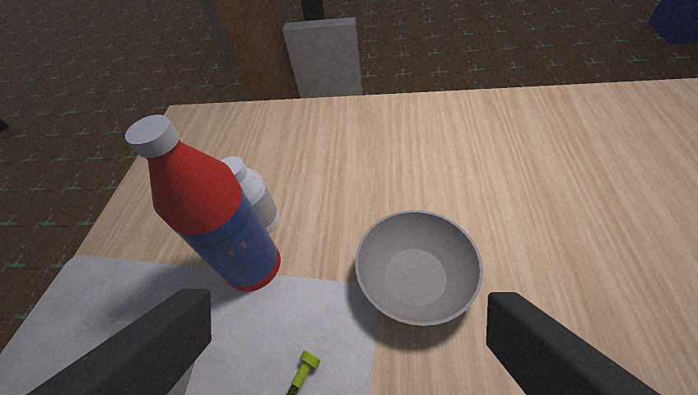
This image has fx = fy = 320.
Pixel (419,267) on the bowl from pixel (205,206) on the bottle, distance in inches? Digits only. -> 9
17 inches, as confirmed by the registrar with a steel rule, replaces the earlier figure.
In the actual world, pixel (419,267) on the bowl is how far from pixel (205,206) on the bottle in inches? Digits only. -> 17
